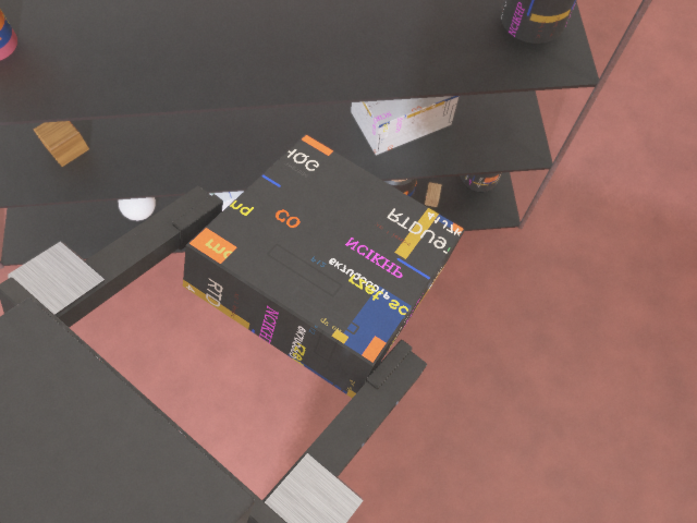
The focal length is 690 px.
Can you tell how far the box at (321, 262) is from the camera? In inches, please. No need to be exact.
Approximately 10 in.
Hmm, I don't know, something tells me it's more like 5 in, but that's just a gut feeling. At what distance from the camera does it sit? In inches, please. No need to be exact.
About 10 in.
